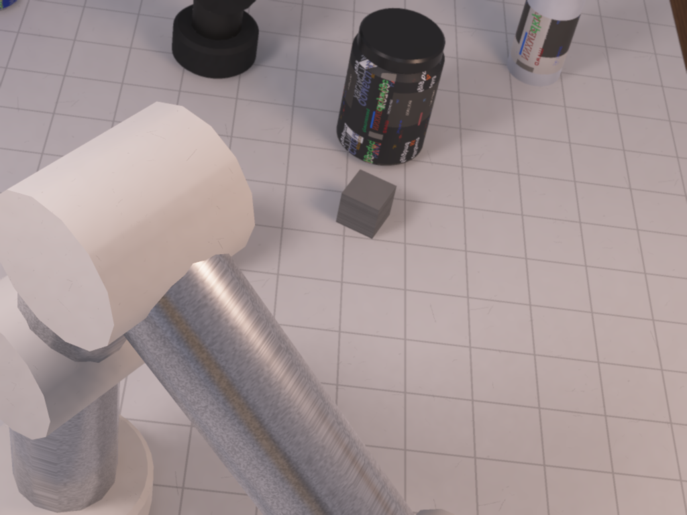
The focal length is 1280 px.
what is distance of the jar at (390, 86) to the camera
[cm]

107

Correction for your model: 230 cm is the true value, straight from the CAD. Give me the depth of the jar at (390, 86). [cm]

230

